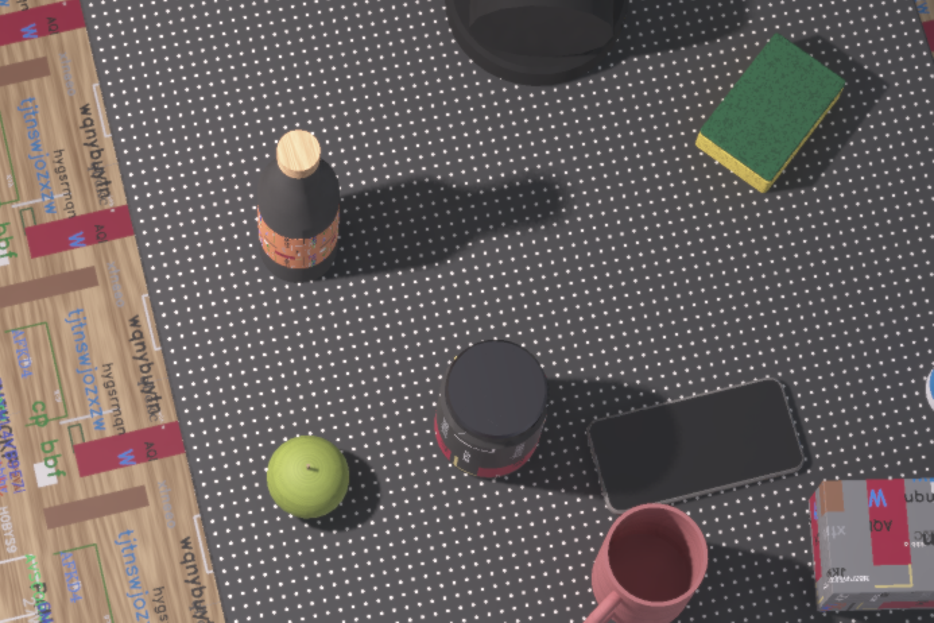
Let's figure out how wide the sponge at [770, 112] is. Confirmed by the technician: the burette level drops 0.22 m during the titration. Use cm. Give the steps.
Depth ≈ 241.1 cm
Edges: (735, 85), (805, 139)
Apparent size = √((805 - 735)² + (139 - 85)²) = 88 px
Focal length ≈ 3150 px
True size = depth × apparent size / focal length = 241.1 × 88 / 3150 = 6.7 cm
